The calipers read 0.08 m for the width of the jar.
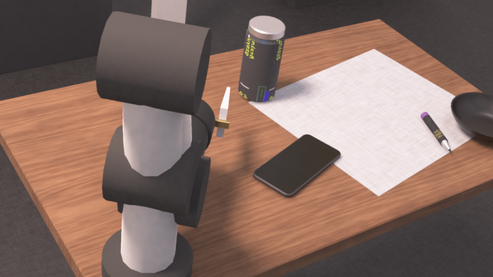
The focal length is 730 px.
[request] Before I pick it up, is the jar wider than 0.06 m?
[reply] yep
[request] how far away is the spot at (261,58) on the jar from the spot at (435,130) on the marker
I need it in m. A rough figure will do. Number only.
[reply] 0.4
